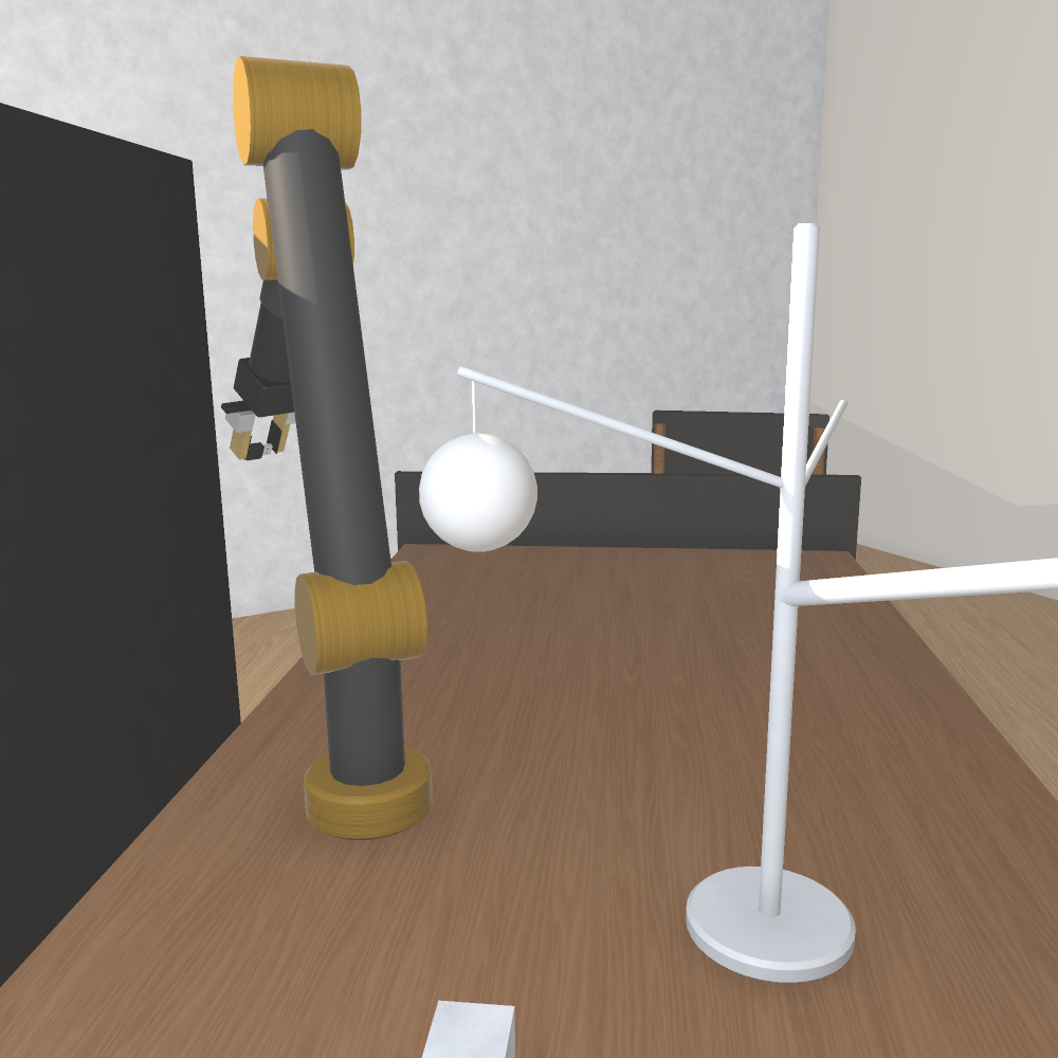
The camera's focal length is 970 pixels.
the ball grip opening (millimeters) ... 62
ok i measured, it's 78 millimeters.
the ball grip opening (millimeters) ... 78
